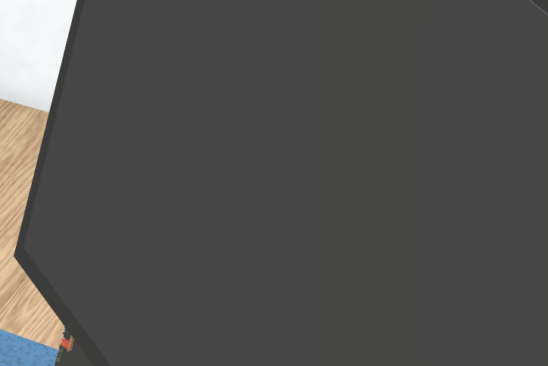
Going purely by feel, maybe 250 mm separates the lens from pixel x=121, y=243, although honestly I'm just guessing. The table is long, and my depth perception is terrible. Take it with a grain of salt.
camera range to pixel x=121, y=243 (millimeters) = 1135
